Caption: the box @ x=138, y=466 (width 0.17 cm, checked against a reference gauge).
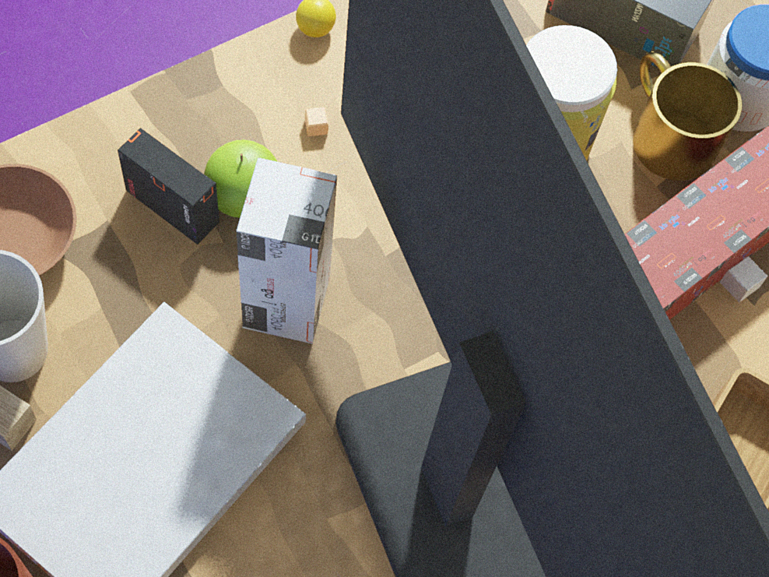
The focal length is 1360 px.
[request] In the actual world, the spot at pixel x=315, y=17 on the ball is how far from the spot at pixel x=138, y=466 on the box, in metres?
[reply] 0.475 metres
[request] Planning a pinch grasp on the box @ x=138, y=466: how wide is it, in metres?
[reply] 0.17 cm can't be right. It looks like about 0.166 metres.
